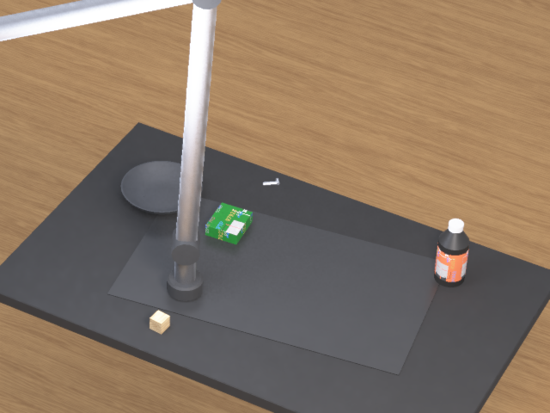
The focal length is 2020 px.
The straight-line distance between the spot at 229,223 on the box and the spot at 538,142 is 2 meters.
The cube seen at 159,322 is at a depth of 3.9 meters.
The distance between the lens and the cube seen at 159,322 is 3.9 meters.
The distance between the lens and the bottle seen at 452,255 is 4 meters.
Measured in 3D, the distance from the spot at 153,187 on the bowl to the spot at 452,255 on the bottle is 0.7 meters.
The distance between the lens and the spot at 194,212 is 3.9 meters.
